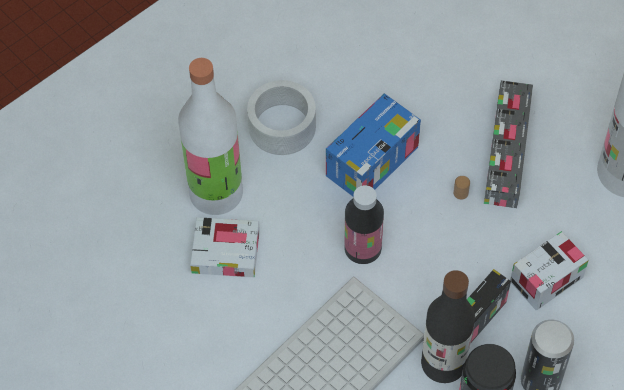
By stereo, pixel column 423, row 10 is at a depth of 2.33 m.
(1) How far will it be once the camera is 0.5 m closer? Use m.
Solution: That comes to 1.83 m.
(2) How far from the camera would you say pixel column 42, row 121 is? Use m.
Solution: The depth is 2.23 m.
